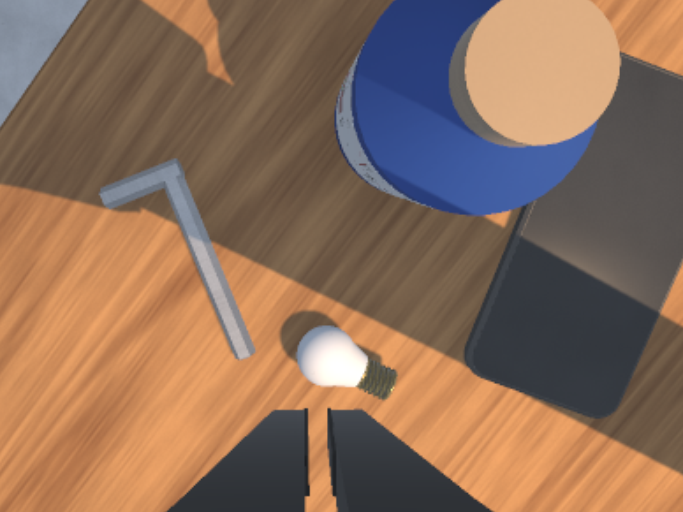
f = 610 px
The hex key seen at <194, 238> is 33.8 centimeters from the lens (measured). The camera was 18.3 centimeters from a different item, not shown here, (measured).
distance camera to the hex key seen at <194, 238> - 33.8 centimeters
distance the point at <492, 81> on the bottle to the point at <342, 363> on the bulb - 20.5 centimeters
